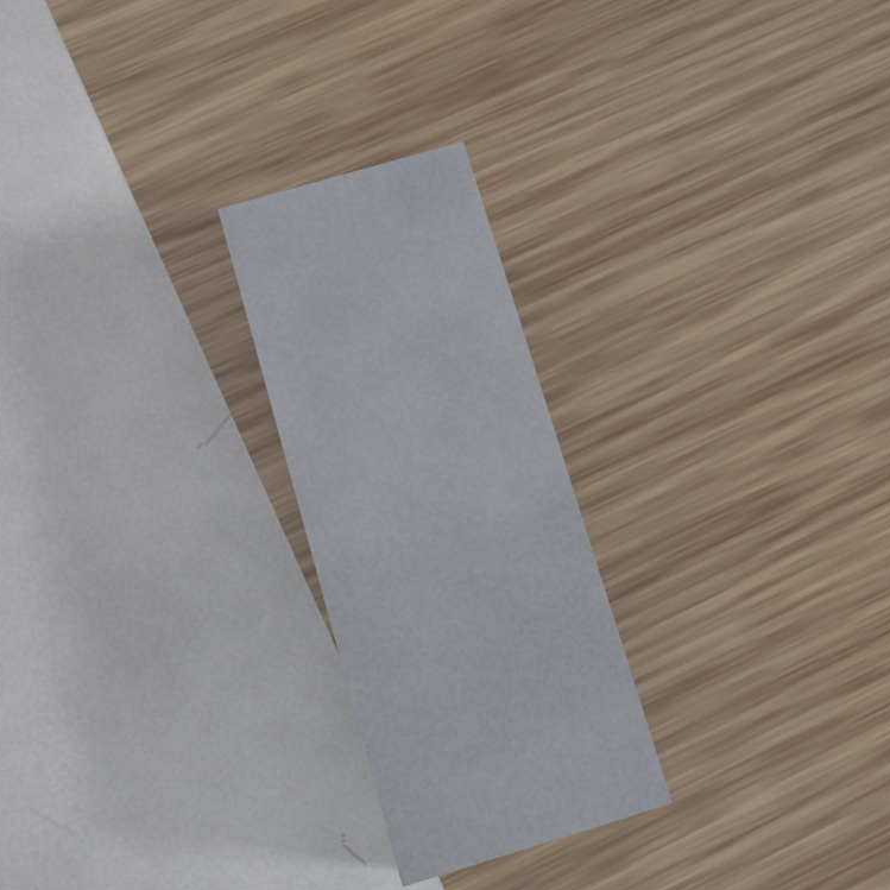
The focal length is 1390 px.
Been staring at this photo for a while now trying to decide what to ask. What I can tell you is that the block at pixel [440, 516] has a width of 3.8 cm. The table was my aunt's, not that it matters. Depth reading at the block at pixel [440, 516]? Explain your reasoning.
True size = 3.8 cm (your figure)
Edge pixels: (310, 547), (568, 476)
Size in the image = √((568 − 310)² + (547 − 476)²) = 268 px
Distance = focal length × true size / size in the image = 1390 × 3.8 / 268 = 19.7 cm
